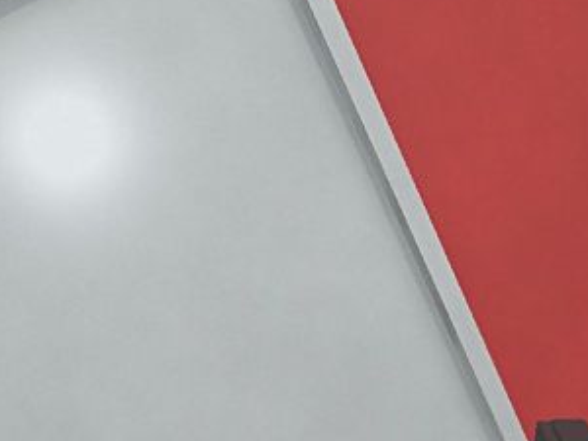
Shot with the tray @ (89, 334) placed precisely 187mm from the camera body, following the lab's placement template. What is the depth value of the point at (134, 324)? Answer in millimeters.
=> 189mm
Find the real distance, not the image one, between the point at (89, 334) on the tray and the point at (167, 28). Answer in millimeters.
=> 69mm
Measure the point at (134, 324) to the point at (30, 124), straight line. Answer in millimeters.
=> 49mm
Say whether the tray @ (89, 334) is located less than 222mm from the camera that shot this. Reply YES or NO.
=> YES
